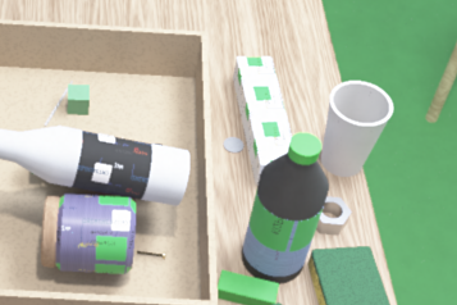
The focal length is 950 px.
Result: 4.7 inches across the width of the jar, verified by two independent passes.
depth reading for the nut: 54.9 inches
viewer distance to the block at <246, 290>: 50.5 inches
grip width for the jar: 4.7 inches
